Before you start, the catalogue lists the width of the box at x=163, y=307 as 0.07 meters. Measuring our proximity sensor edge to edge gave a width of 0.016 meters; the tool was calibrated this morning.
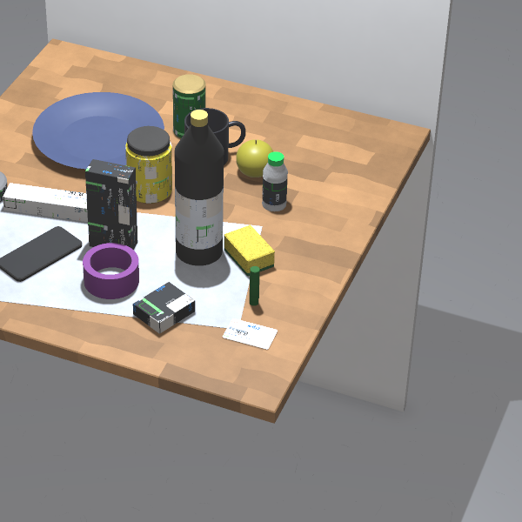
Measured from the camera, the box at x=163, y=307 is 2.23 meters away.
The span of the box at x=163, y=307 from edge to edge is 0.07 meters.
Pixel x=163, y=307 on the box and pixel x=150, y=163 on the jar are 0.25 meters apart.
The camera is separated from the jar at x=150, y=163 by 2.39 meters.
